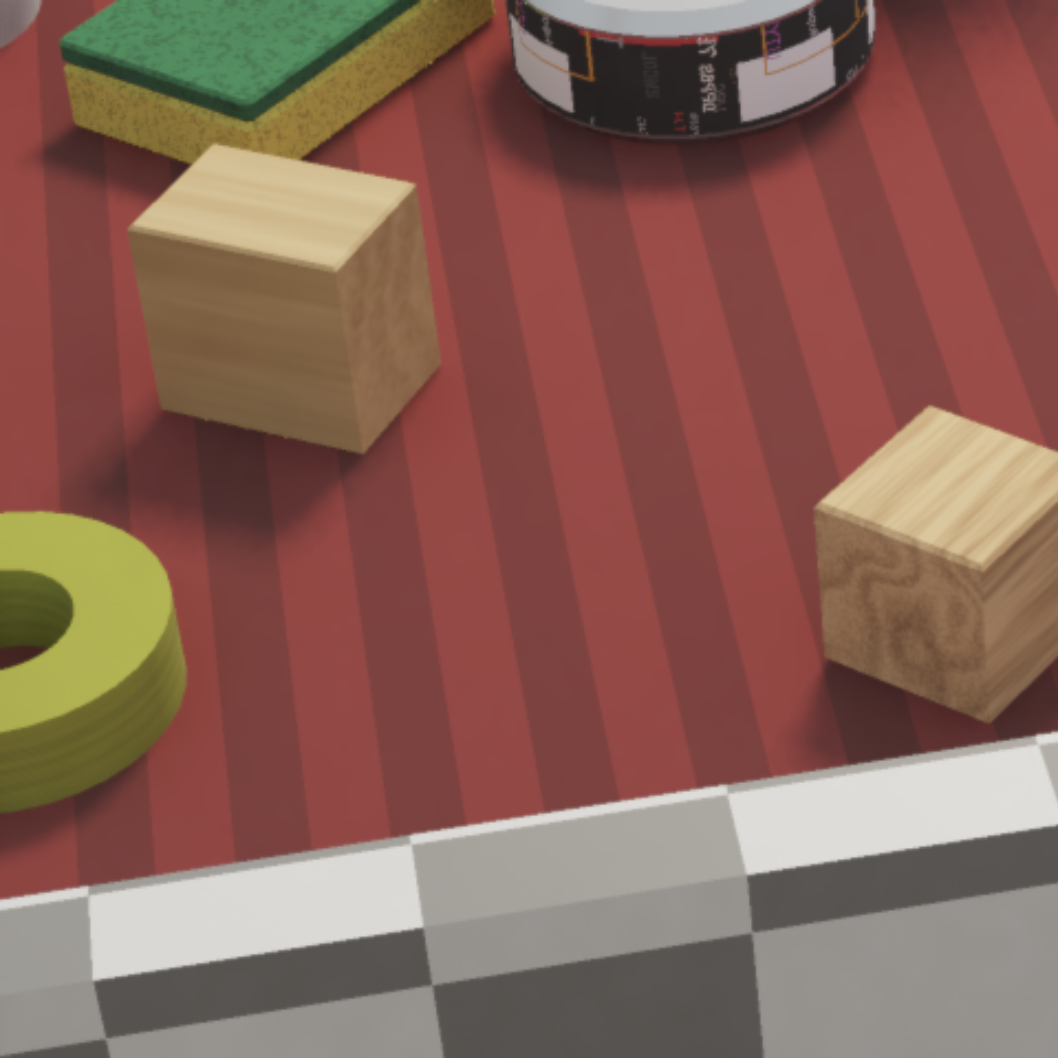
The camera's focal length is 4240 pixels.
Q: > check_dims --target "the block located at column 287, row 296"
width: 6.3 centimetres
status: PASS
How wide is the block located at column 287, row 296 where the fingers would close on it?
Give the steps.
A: Physical size: about 6.3 cm (given)
So the width is 6.3 cm.
